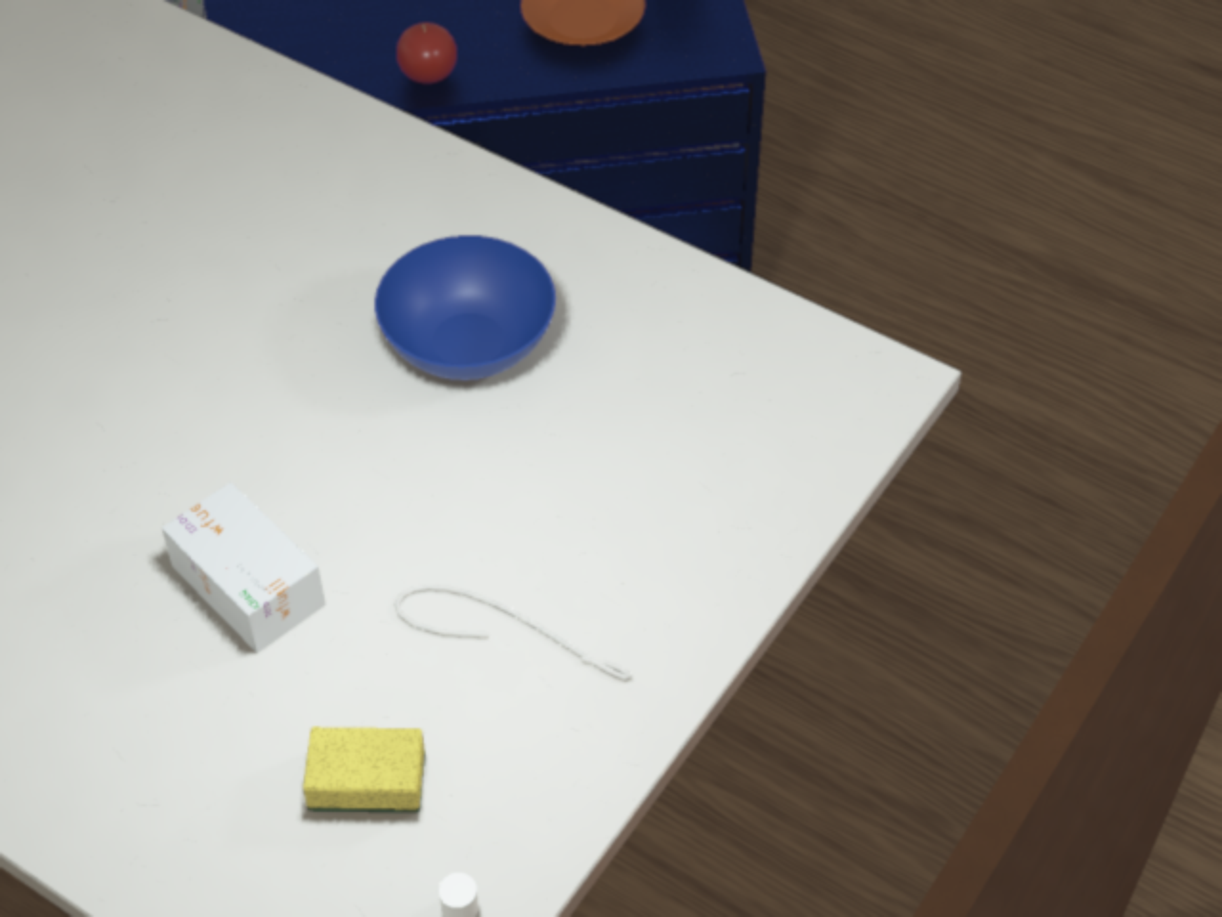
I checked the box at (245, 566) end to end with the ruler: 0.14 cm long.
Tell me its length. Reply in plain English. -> Roughly 0.14 m. The 0.14 cm figure must have the wrong number or unit.
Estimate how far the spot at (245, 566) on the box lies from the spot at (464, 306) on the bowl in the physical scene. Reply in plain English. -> Roughly 0.39 m in a straight line.
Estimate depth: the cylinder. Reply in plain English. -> The cylinder sits about 1.53 m away.
